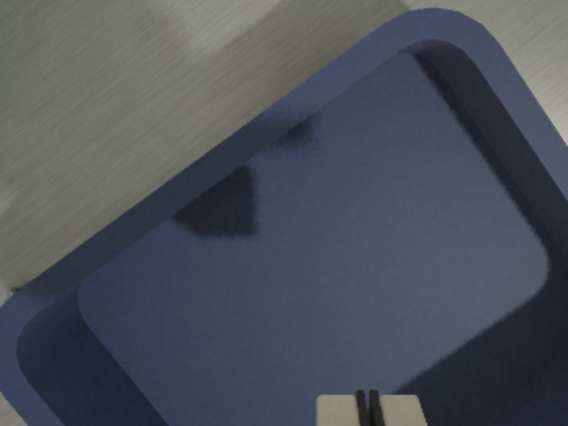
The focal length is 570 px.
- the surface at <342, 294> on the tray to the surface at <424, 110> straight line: 6 centimetres
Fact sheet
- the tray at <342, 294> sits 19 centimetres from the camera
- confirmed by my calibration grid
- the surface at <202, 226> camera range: 18.8 centimetres
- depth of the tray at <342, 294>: 19 centimetres
